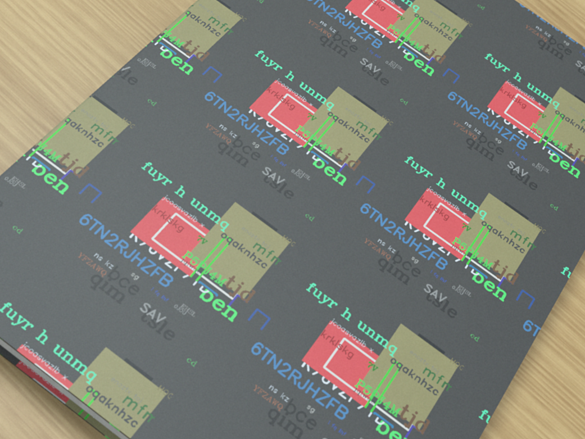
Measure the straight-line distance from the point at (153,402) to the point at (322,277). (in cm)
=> 6.7 cm.
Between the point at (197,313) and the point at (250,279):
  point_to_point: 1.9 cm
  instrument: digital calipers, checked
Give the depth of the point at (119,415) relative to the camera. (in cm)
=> 24.4 cm.
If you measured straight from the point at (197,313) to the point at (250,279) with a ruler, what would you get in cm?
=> 1.9 cm.
